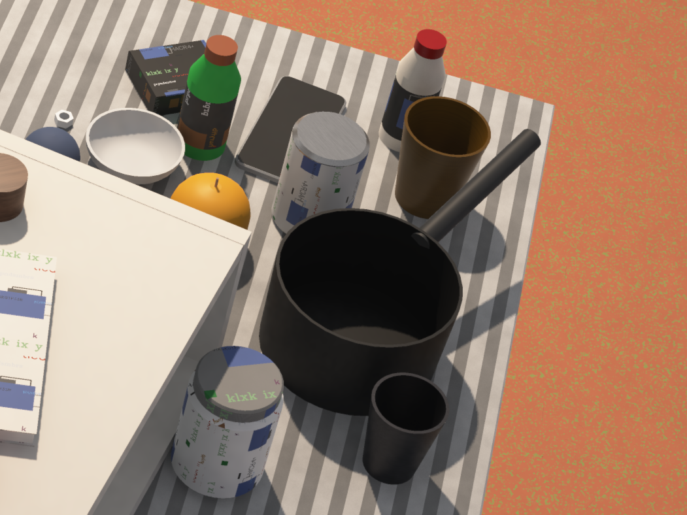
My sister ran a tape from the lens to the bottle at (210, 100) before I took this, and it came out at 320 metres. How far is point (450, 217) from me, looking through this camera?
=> It's roughly 2.08 metres from the lens.
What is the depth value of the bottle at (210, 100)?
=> Roughly 2.16 metres. The 320 metres figure must have the wrong number or unit.
